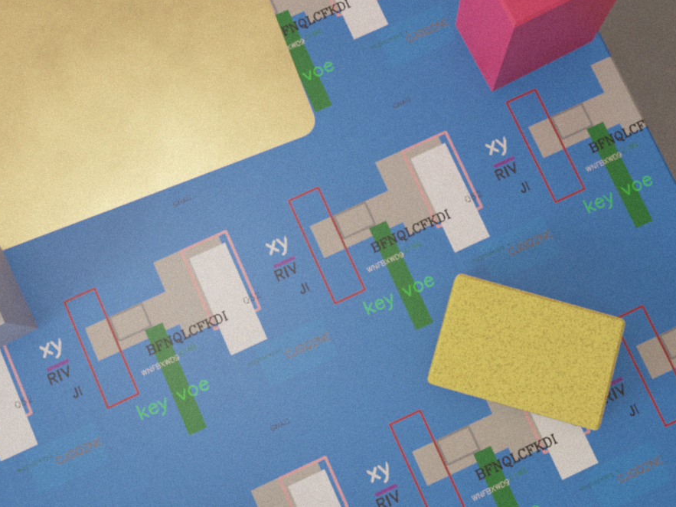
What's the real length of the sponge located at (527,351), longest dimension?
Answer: 112 millimetres, roughly.
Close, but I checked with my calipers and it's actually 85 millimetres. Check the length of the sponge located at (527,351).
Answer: Based on your figure, 85 millimetres.
